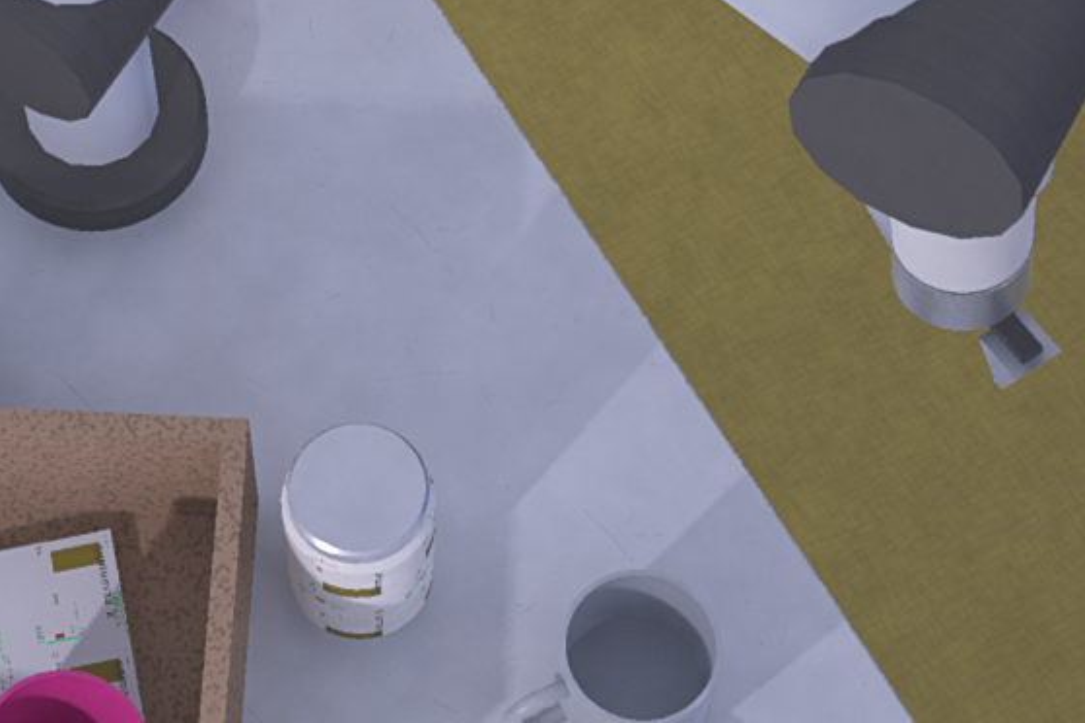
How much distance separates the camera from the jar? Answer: ~1.45 metres
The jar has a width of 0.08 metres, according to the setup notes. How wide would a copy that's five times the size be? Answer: 0.4 metres
